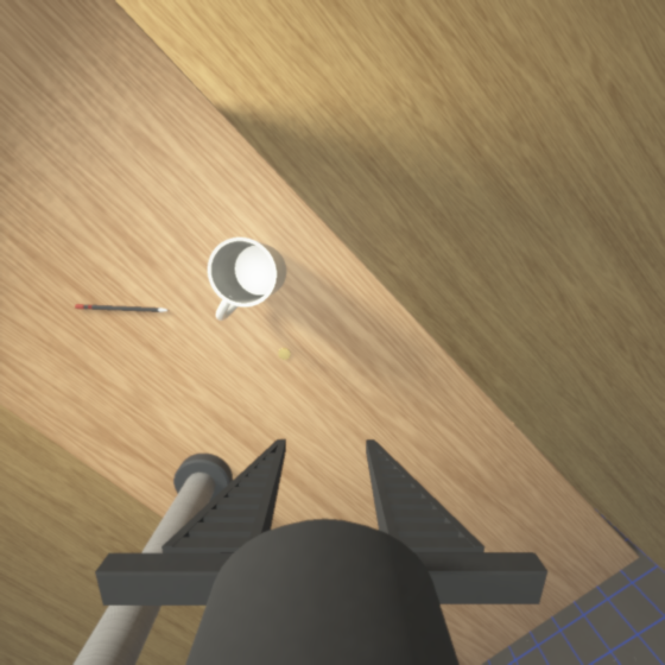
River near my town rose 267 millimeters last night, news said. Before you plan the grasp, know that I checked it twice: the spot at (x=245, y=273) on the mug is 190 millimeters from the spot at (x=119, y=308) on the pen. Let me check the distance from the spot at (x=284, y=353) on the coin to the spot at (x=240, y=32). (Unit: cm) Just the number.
116
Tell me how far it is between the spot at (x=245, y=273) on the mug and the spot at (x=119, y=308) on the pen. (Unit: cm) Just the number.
19
